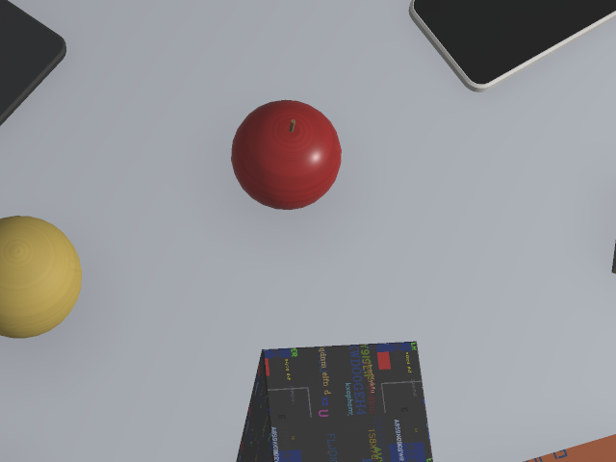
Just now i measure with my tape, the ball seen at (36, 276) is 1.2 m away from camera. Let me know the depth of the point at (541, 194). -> 1.374 m
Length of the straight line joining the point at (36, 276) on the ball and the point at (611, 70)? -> 0.544 m
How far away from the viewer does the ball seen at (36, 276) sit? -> 1.2 m
